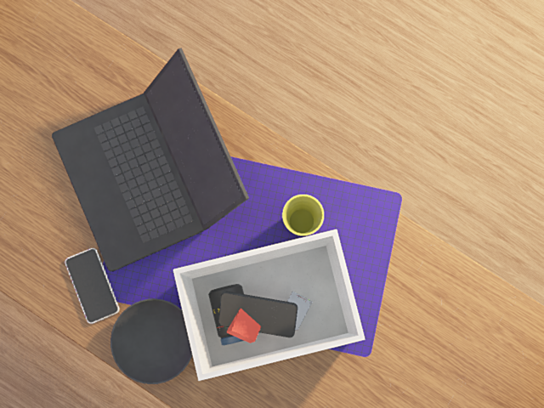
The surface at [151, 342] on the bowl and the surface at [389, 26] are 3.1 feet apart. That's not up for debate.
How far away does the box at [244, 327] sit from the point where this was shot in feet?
3.8 feet

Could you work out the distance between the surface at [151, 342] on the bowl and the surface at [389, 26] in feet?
3.1 feet

